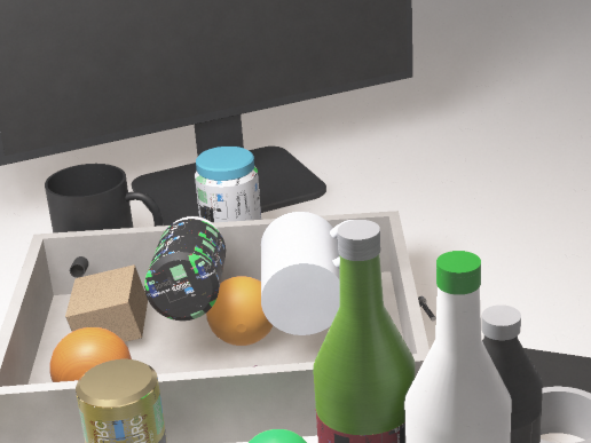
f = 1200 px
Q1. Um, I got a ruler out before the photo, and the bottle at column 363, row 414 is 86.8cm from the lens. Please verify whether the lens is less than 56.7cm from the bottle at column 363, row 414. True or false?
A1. false

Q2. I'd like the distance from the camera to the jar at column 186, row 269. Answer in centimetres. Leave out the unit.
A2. 117.5

